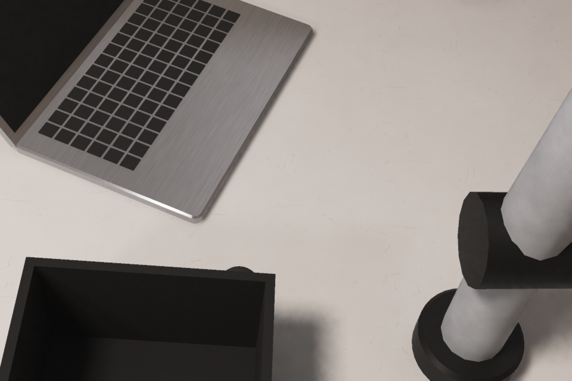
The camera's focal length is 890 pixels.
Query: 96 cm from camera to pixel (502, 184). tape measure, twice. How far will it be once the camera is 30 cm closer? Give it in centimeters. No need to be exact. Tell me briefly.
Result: That would be 66 cm.
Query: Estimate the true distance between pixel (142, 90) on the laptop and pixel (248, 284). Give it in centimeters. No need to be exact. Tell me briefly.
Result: 34 cm
